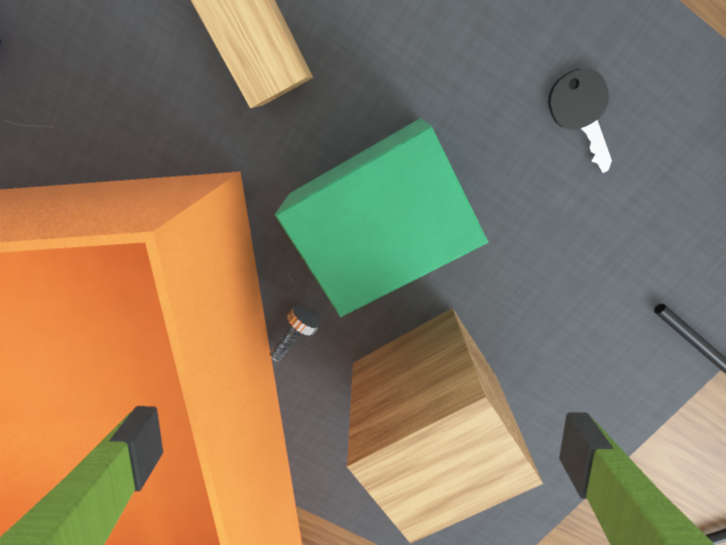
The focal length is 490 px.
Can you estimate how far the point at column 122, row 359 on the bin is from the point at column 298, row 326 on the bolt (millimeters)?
about 90 millimeters
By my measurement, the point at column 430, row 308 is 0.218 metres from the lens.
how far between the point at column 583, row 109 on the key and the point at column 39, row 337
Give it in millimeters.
about 252 millimeters
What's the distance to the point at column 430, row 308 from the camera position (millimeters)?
218 millimeters
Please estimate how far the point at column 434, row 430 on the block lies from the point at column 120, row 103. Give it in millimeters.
about 168 millimeters
